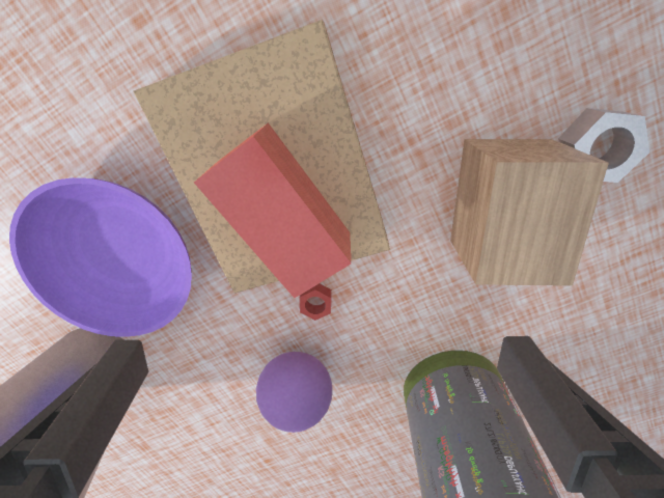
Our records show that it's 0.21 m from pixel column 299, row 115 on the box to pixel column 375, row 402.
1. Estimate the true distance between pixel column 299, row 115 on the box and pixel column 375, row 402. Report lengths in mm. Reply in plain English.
From what you told me, 210 mm.
